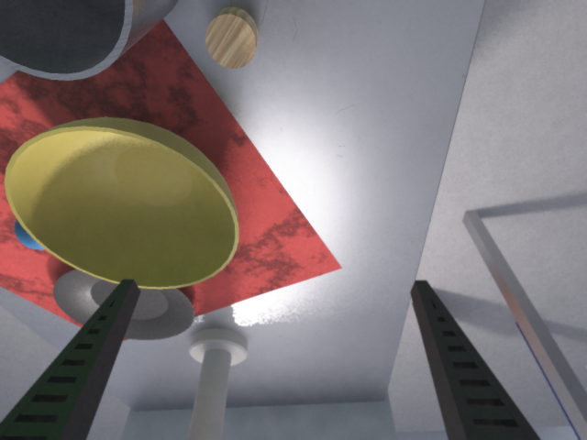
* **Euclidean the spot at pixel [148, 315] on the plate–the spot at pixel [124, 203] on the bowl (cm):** 21.4
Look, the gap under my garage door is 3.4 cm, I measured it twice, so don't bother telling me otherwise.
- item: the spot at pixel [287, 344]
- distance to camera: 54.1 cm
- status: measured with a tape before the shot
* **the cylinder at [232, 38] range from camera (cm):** 21.4
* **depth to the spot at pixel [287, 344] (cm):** 54.1
